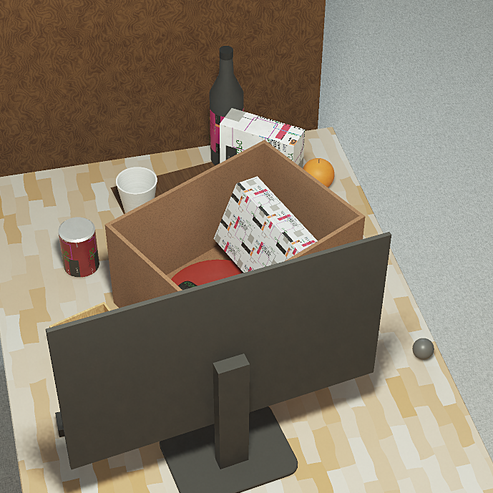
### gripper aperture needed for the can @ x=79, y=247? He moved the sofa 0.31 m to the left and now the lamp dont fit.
0.07 m.

